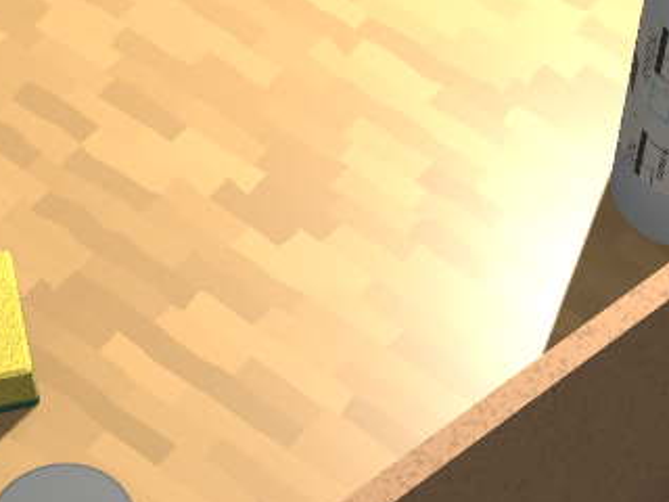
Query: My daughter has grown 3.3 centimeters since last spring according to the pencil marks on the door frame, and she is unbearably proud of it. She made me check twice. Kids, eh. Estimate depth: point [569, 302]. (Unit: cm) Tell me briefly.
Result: It's roughly 103.8 centimeters from the lens.
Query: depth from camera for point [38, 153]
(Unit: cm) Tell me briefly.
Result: It's roughly 108.4 centimeters from the lens.
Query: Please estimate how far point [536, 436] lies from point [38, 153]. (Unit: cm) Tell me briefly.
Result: roughly 38.4 centimeters
